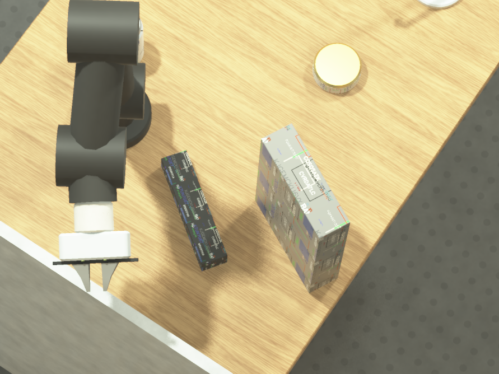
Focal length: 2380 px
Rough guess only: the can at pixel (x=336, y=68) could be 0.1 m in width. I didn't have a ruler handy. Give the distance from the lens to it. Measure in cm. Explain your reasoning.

Physical span: about 8.5 cm
Opposite edges: (312, 68), (361, 68)
Span in pixels = 361 - 312 = 49 px
Distance from the camera = focal length * physical span / span in pixels = 2380 * 8.5 / 49 = 412.9 cm
